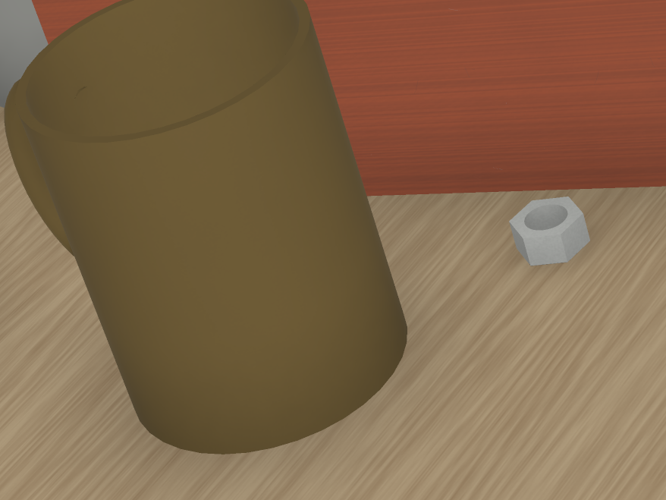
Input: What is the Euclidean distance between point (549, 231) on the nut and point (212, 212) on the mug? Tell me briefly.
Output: Around 12.1 cm.
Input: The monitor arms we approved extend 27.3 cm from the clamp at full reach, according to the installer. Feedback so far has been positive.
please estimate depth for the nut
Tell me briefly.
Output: Roughly 71.8 cm.
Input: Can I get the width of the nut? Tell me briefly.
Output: Around 2.1 cm across.
